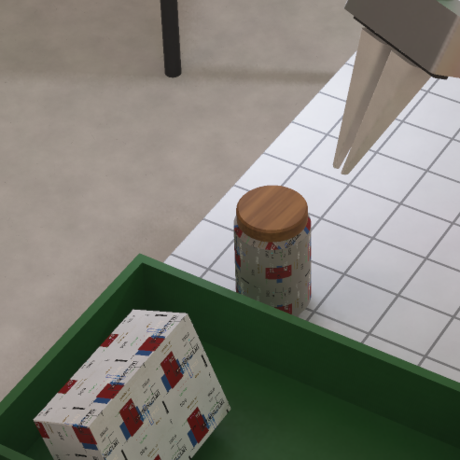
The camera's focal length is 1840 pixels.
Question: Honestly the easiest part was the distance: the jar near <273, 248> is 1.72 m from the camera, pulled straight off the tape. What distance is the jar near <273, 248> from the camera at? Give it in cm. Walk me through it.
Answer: Depth ~ 172.0 cm (as stated)
No estimate is needed, so the answer is 172.0 cm.
